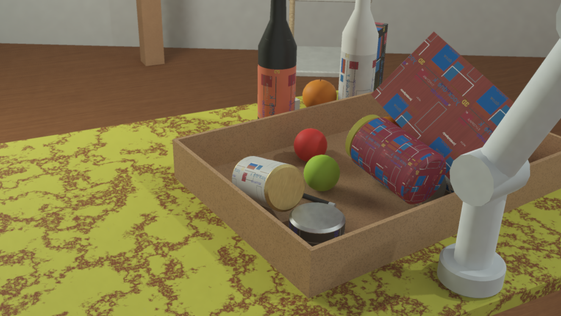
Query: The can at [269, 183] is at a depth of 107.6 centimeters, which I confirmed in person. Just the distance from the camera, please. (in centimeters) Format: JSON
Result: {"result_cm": 107.6}
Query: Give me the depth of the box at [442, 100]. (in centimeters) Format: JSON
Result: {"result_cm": 116.6}
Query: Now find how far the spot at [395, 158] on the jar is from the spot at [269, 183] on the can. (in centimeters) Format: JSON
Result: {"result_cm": 22.5}
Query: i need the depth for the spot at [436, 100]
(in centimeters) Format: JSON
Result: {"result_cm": 117.3}
